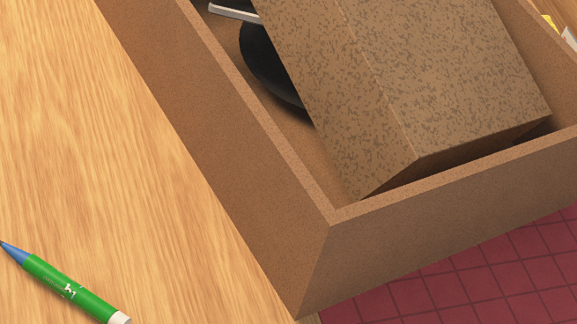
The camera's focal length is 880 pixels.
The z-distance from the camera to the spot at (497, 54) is 73.6 cm.
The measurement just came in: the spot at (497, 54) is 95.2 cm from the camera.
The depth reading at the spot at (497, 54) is 95.2 cm.
